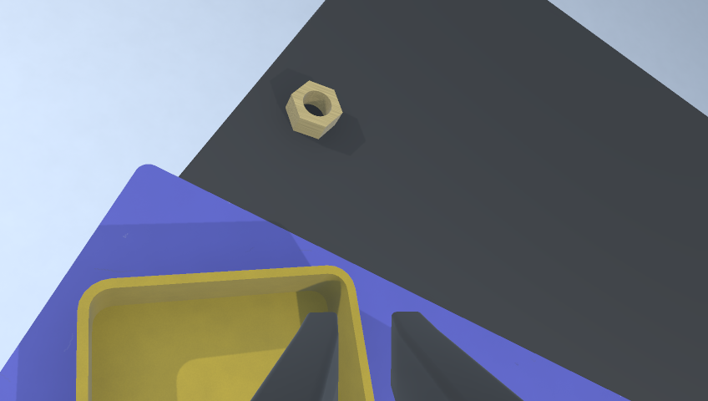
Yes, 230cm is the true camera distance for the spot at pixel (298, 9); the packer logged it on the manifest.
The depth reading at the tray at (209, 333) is 49.9cm.
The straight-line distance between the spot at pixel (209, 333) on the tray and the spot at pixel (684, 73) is 340.3cm.
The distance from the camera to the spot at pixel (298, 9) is 230cm.
